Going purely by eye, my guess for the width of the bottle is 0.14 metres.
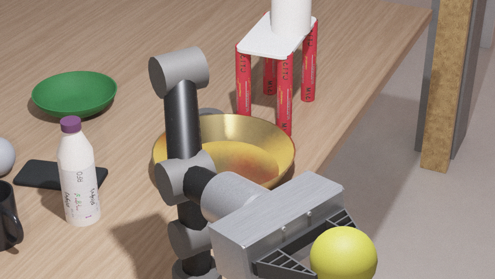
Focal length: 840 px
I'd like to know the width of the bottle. About 0.05 metres.
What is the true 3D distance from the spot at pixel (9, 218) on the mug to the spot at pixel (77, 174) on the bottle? About 0.12 metres.
